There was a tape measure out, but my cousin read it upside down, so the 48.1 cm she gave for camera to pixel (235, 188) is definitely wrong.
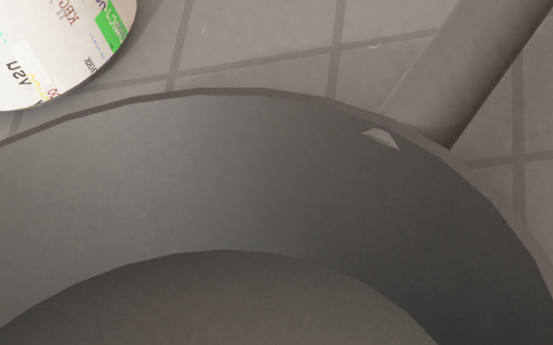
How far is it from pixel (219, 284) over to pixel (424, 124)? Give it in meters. That's roughly 0.08 m.
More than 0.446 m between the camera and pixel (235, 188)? no
